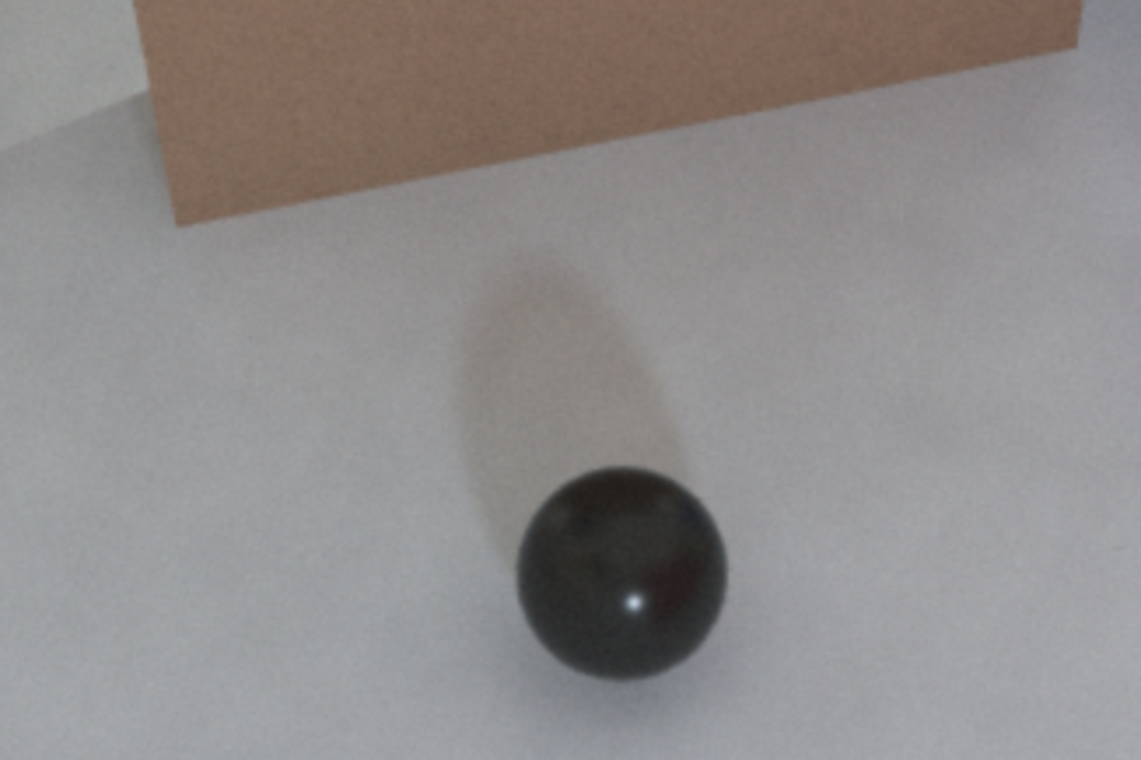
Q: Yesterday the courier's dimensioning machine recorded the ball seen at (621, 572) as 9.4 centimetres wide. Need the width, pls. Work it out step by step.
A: Real size = 9.4 cm, as given
So the width is 9.4 cm.
